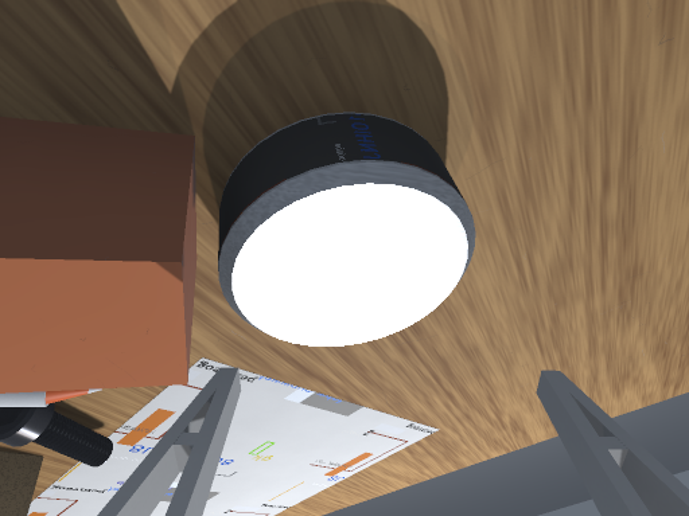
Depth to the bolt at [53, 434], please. 21.7 cm.
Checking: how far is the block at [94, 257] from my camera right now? 9.6 cm.
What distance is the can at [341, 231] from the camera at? 12.9 cm.
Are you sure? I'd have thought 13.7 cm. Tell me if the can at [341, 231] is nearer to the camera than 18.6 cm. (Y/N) Y.
